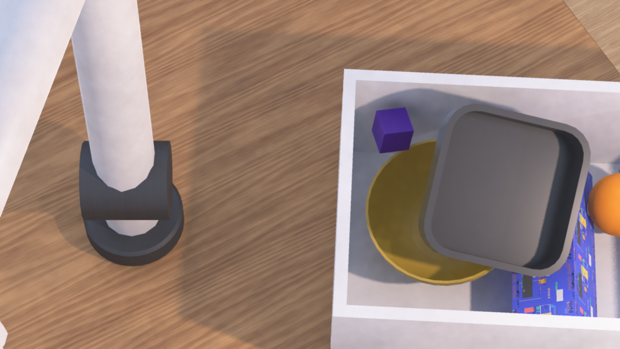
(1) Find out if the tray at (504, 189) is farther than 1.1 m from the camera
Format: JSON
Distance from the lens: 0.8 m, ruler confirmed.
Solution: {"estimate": false}
